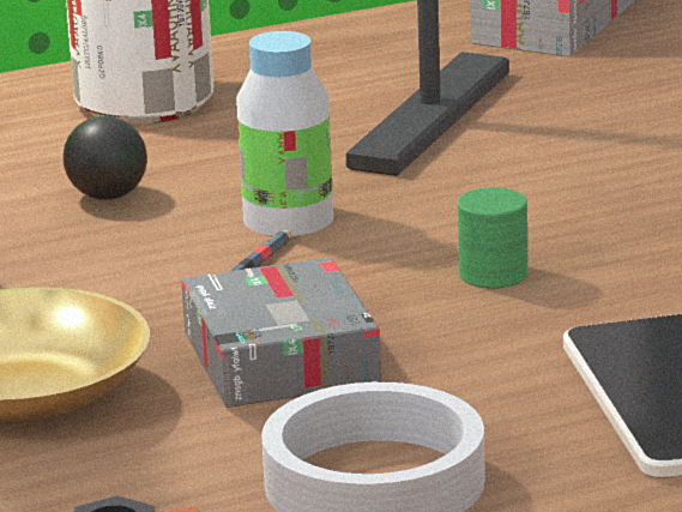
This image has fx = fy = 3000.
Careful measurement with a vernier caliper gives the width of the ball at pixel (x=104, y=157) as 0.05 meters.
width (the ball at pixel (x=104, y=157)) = 0.05 meters
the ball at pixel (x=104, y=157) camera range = 1.81 meters
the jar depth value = 1.92 meters
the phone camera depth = 1.58 meters
